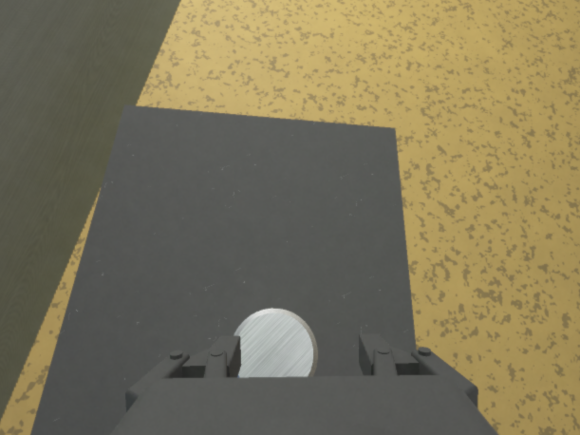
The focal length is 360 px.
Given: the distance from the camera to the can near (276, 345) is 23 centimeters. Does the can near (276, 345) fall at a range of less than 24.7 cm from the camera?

yes

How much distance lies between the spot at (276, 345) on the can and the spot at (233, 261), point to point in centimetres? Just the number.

14.1

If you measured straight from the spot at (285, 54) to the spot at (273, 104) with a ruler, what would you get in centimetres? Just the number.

8.5

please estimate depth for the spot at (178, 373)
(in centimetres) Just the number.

11.1

